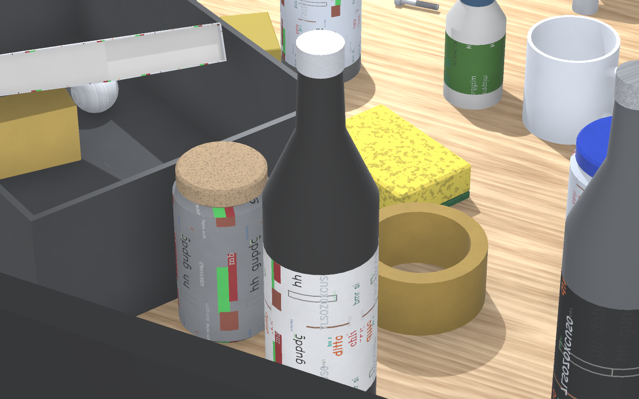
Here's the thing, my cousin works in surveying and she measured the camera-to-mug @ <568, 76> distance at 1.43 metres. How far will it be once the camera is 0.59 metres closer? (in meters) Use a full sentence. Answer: Going by the figure you gave, it's 0.84 metres.
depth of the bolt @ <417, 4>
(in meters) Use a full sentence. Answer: The depth of the bolt @ <417, 4> is 1.61 metres.
